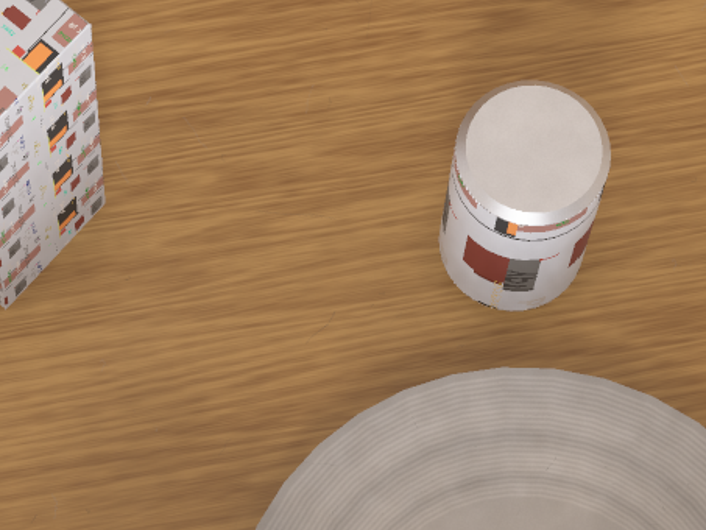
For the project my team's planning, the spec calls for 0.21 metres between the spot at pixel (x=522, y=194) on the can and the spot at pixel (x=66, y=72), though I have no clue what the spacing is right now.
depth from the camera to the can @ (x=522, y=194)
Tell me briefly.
Somewhere near 1.47 metres.

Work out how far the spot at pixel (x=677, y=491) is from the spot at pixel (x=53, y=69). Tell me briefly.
The distance is about 0.35 metres.

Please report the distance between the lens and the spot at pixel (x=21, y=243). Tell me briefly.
That's 1.52 metres.

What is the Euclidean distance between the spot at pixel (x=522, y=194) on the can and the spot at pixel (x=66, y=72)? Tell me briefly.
Looks like 0.2 metres.

